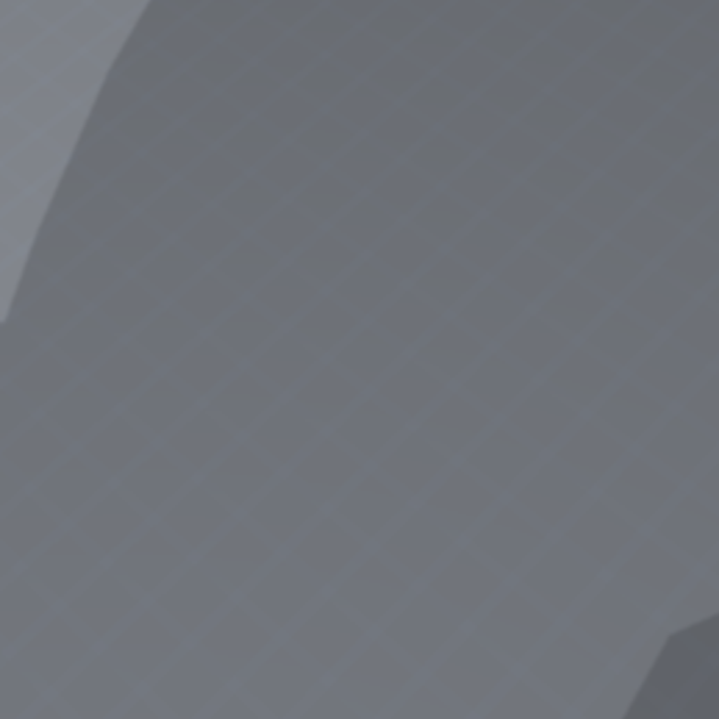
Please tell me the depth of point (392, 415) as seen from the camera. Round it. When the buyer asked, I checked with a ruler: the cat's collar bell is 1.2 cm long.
20 cm

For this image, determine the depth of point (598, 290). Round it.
20 cm

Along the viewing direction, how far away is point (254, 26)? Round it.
24 cm

